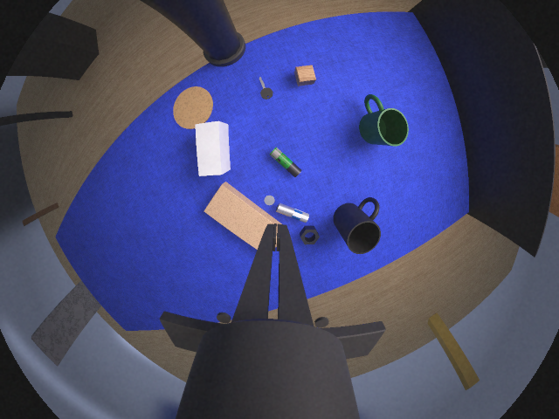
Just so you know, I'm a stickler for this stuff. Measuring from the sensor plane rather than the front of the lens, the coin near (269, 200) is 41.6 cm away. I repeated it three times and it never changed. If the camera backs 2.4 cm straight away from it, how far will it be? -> That comes to 44 cm.
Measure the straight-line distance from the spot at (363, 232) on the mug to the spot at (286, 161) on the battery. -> Straight line: 23.1 cm.
